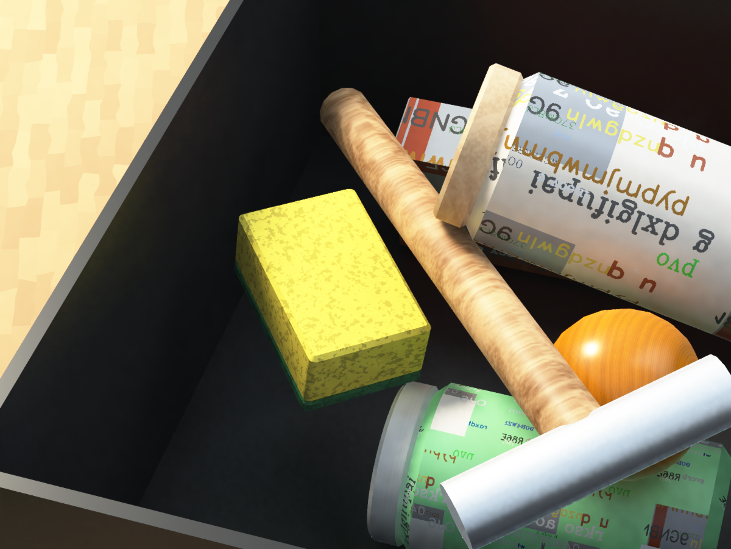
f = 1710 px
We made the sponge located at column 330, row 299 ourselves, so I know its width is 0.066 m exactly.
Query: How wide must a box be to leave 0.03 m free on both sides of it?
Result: 0.126 m
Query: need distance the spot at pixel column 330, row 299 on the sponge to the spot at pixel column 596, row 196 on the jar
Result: 0.124 m
